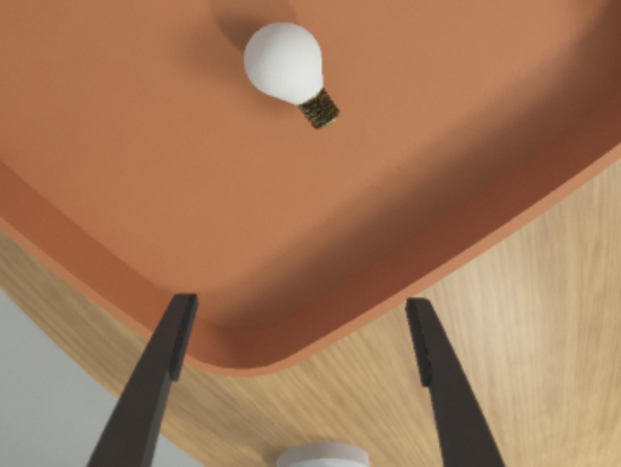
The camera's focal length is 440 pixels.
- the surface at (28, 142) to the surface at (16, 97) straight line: 2.5 cm.
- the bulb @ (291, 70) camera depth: 15.3 cm.
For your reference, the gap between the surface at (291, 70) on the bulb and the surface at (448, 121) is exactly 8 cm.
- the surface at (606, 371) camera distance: 31 cm.
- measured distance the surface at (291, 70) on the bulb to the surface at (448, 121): 8 cm.
